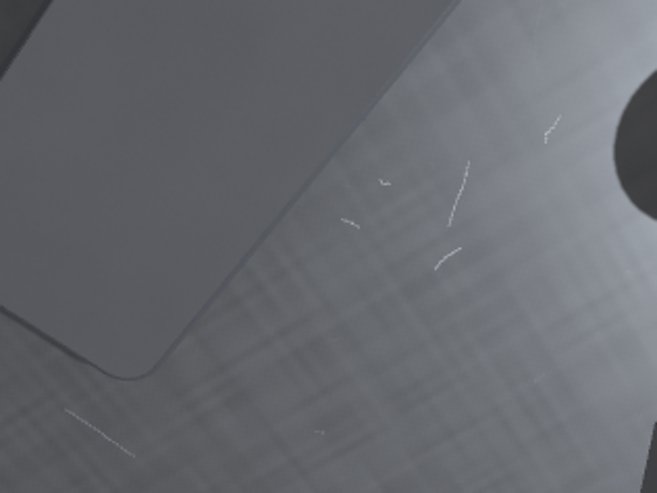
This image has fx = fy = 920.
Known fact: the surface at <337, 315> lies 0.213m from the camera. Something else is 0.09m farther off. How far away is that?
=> That would be 0.303m.
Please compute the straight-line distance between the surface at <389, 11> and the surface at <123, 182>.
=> It comes to 0.064m.
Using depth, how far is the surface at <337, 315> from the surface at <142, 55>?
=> 0.074m
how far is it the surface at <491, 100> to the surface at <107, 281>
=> 0.091m
